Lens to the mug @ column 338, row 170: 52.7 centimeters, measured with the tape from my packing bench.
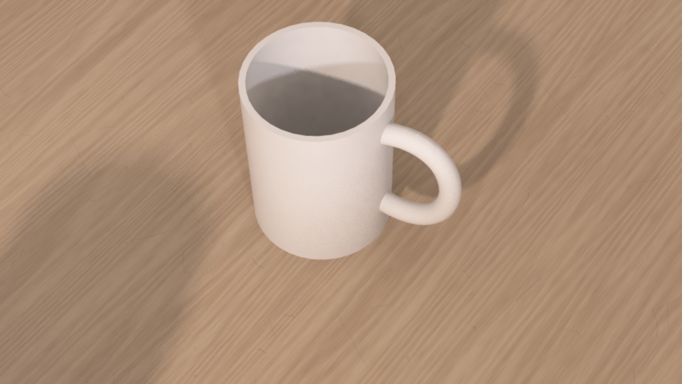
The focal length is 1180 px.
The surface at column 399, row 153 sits 62.2 centimeters from the camera.
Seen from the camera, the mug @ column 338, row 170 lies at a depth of 52.7 centimeters.
